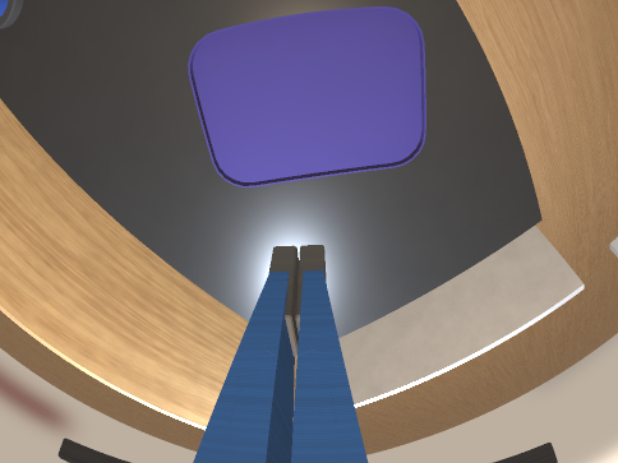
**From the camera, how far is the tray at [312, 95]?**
approx. 346 millimeters

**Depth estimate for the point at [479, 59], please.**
approx. 313 millimeters

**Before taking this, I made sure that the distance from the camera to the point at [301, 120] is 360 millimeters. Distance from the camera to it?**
360 millimeters

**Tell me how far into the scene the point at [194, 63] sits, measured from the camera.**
approx. 311 millimeters

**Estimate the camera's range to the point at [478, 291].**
approx. 573 millimeters

